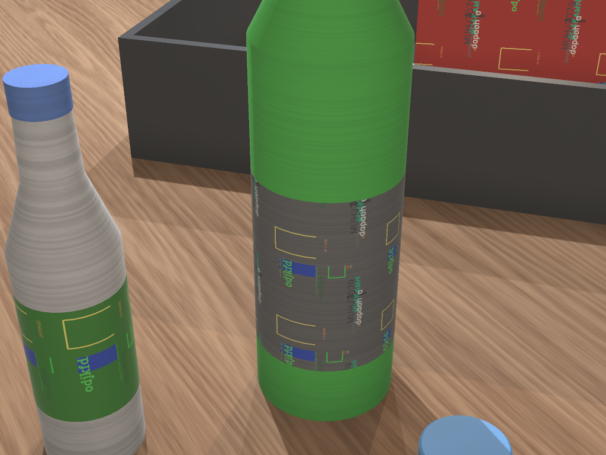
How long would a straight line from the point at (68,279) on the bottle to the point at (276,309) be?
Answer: 12.8 centimetres.
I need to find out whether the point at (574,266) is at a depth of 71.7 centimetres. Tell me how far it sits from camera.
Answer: 69 centimetres.
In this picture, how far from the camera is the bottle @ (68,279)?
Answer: 43.9 centimetres.
